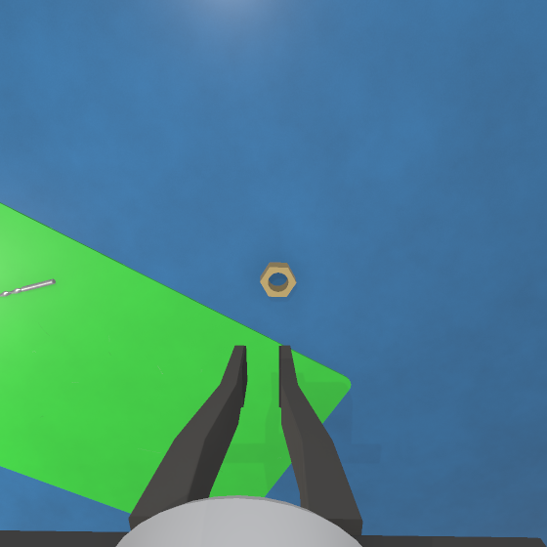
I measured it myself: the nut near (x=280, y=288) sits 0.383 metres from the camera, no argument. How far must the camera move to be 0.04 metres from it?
0.343 metres.
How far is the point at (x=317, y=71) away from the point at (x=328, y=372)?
Around 0.349 metres.
